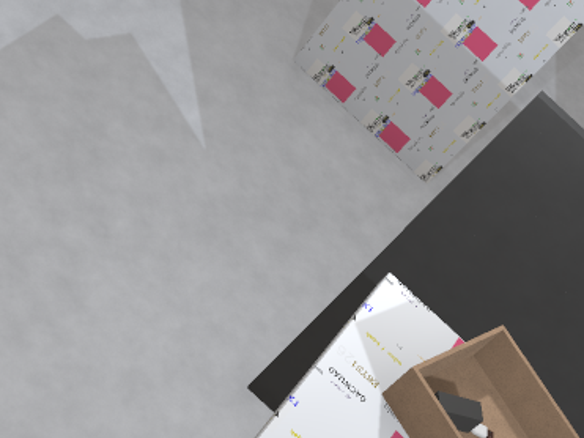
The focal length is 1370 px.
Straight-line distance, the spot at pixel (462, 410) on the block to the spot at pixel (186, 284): 3 feet.
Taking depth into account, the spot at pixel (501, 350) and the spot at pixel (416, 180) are 5 feet apart.
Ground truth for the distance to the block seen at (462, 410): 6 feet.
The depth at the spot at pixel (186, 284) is 9 feet.
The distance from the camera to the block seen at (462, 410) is 6 feet.
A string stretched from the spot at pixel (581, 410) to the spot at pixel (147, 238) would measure 3 feet.
